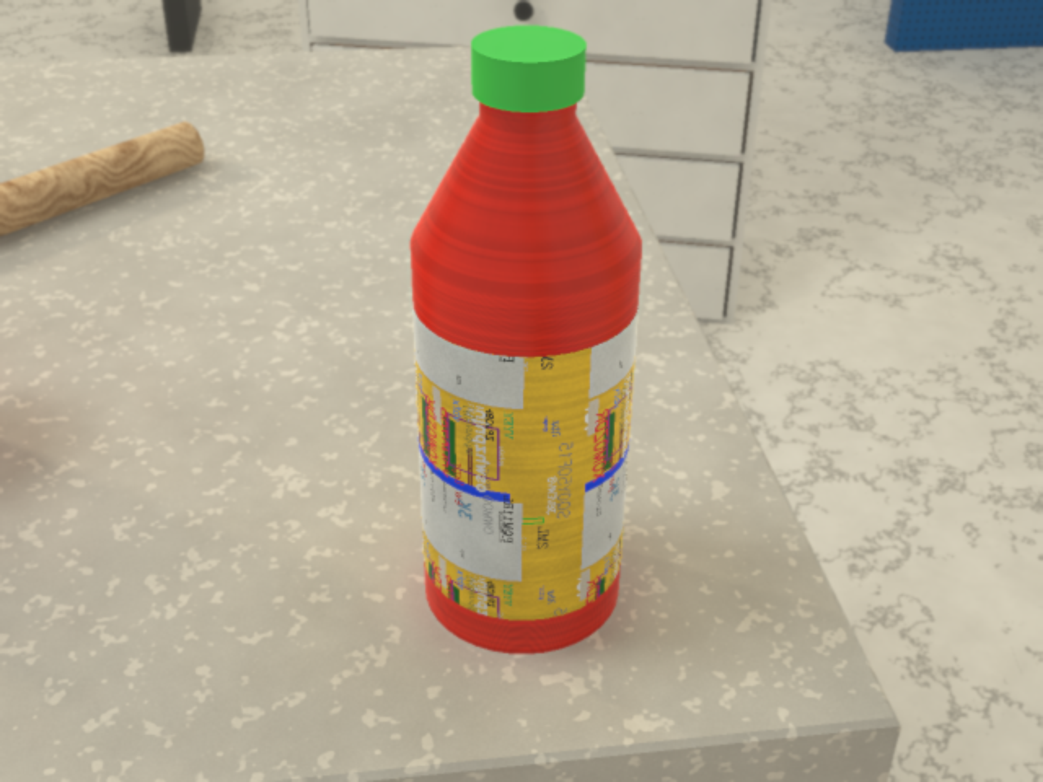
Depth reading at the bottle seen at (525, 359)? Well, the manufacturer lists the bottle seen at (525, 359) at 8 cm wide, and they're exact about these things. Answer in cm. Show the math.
True size = 8.0 cm (as stated)
Endpoints: (414, 339), (636, 339)
Size in pixels = 636 - 414 = 222 px
Focal length ≈ 1270 px
Depth = focal length * true size / size in pixels = 1270 * 8.0 / 222 = 45.8 cm
